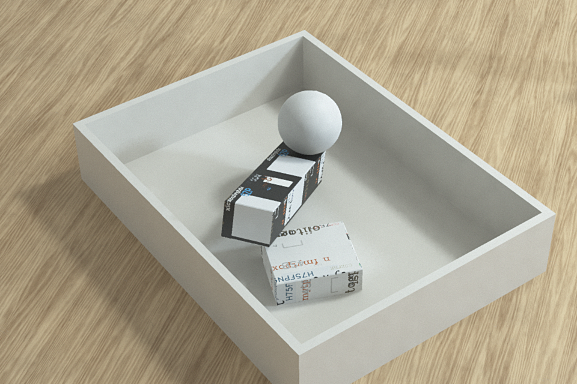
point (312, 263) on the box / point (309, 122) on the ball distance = 15.2 cm
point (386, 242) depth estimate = 120.3 cm
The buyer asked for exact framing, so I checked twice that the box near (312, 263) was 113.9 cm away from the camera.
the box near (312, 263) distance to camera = 113.9 cm
